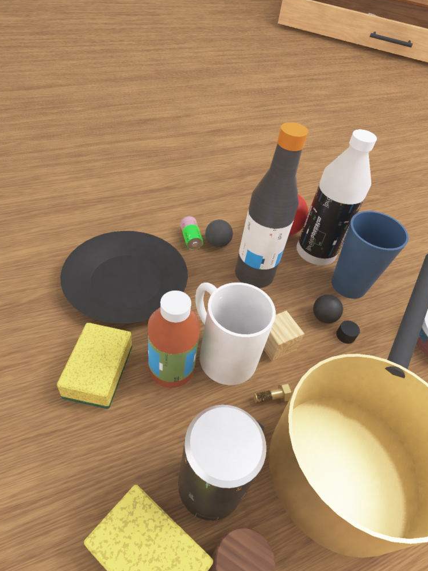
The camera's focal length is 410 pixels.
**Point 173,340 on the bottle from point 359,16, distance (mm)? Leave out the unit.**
1307

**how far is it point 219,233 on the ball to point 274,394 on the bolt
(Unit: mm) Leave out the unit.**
255

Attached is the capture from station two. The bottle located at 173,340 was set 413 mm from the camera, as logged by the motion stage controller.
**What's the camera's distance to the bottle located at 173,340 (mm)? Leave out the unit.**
413

